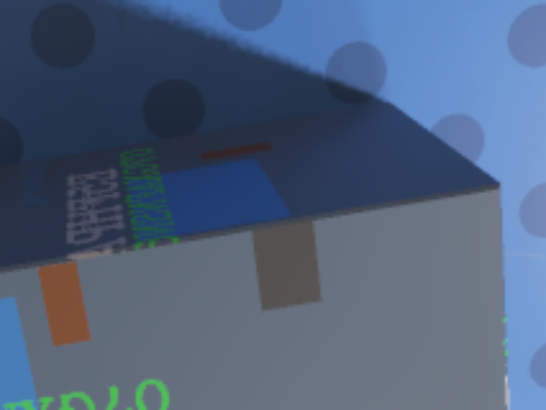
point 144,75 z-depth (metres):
0.262
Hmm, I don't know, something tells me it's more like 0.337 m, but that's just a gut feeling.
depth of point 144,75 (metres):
0.262
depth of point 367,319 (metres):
0.207
